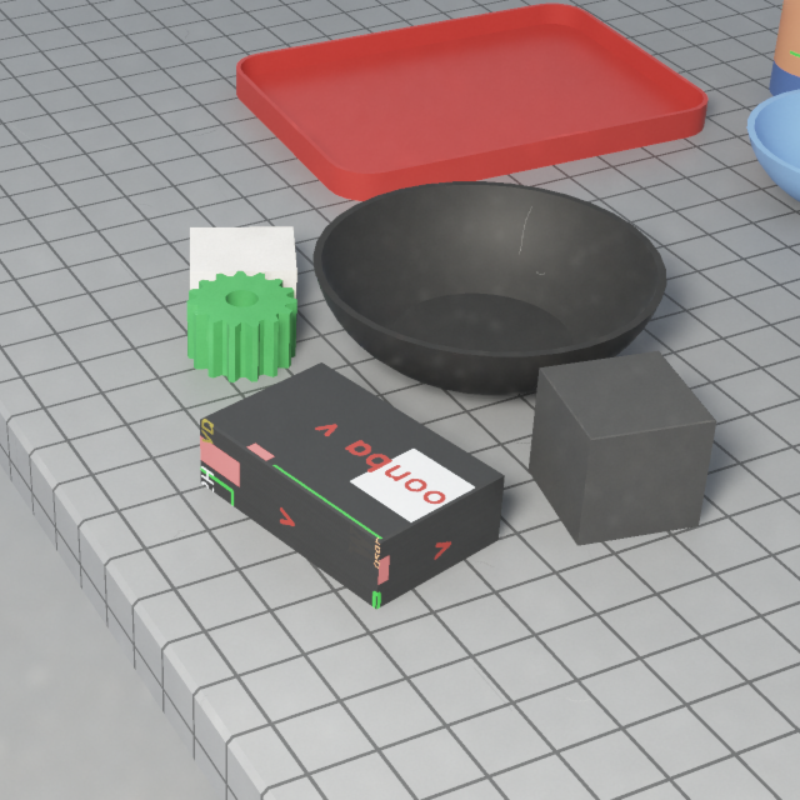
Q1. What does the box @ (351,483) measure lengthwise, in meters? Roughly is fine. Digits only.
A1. 0.09

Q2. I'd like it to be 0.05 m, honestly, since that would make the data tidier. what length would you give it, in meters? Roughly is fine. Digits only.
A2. 0.09

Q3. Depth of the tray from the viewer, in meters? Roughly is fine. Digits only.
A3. 0.9

